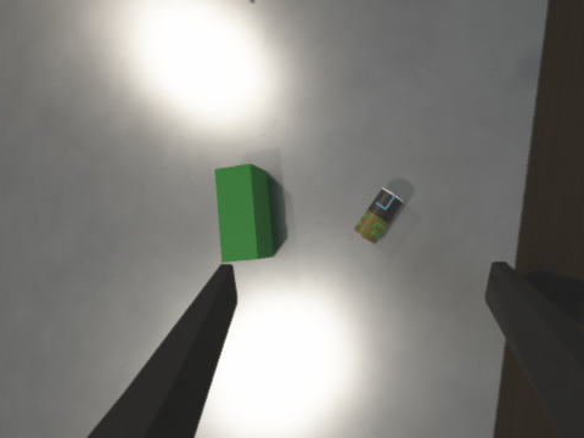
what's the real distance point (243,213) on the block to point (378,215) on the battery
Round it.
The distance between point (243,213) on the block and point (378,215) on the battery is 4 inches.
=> 4 inches
